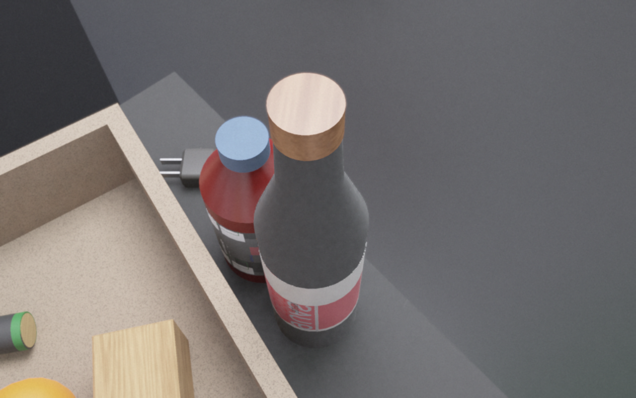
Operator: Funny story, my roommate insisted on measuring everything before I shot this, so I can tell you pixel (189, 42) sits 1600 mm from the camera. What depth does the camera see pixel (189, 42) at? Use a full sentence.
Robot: Relative to the camera, pixel (189, 42) sits at a depth of 1600 mm.
